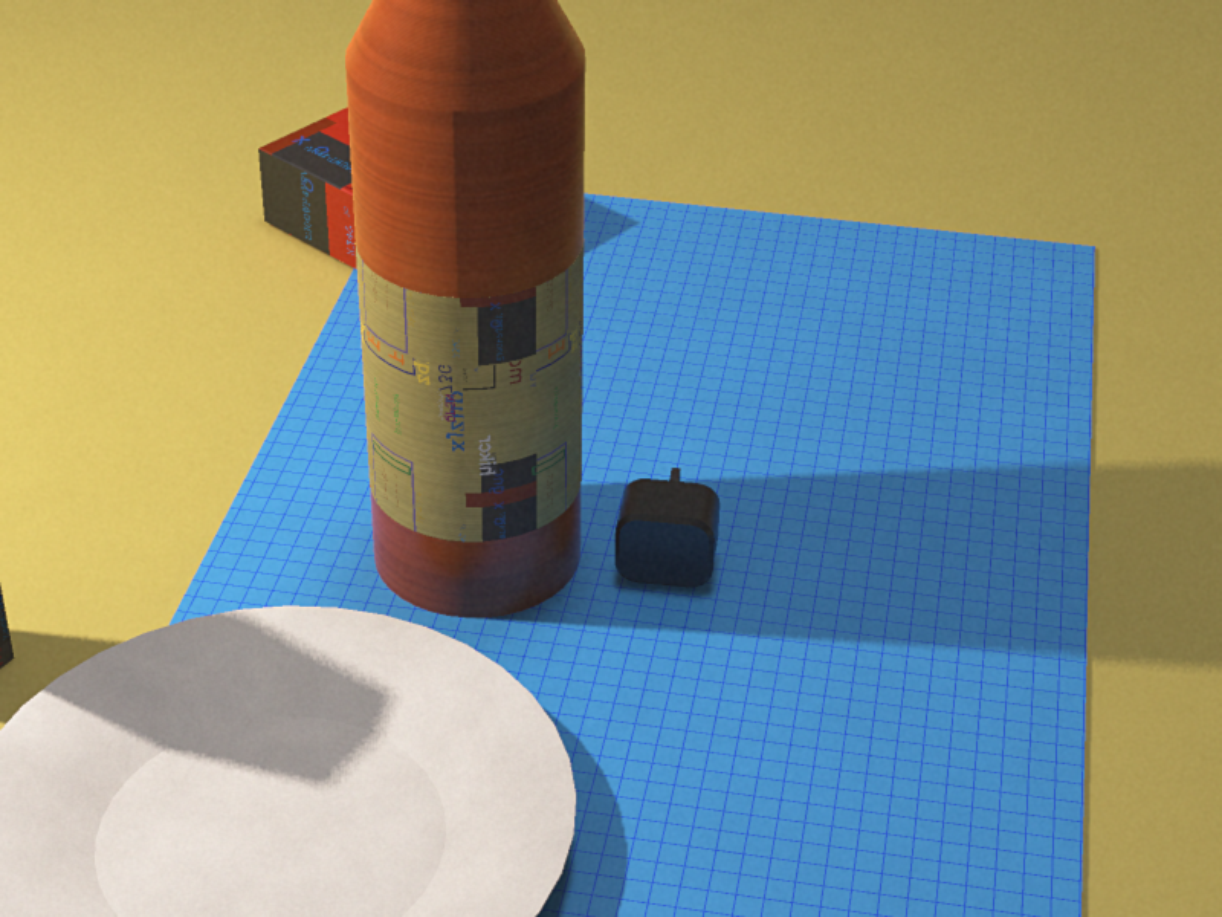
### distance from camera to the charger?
around 94.2 cm

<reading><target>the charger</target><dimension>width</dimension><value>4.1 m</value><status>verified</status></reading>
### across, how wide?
It looks closer to 4.1 cm, so I'd double-check that 4.1 m.

